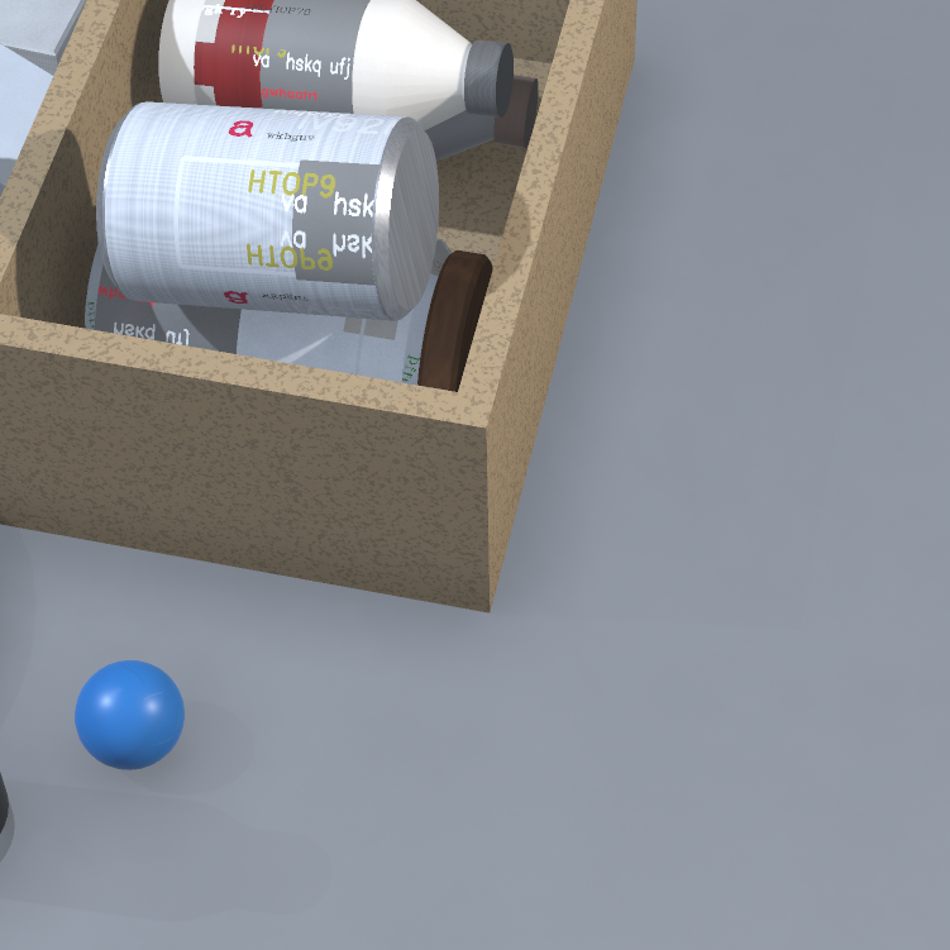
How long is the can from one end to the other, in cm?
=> ~12.6 cm.
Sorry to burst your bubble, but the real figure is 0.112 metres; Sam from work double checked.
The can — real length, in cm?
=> 11.2 cm.
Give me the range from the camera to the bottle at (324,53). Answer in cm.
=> ~95.6 cm.
